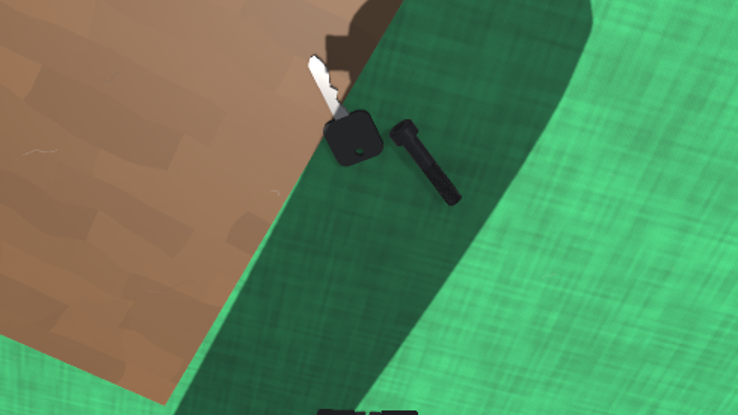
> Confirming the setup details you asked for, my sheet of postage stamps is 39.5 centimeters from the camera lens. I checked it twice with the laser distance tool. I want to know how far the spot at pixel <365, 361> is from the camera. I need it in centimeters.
Around 37.9 centimeters
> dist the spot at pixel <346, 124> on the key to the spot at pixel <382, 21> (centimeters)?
Around 4.9 centimeters
